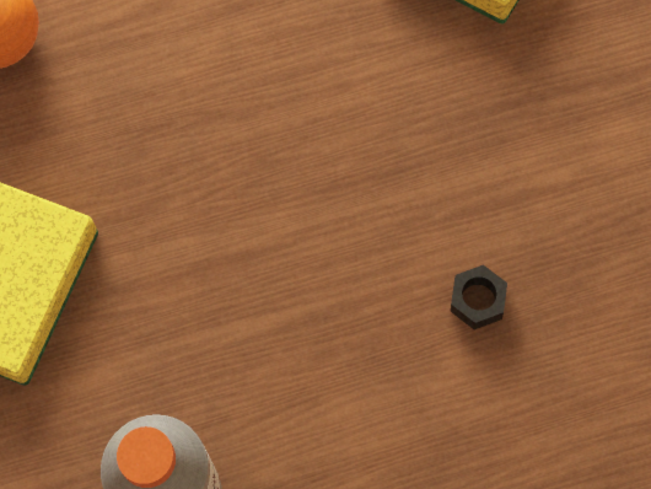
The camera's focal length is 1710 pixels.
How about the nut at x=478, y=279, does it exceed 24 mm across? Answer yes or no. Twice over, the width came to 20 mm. No.
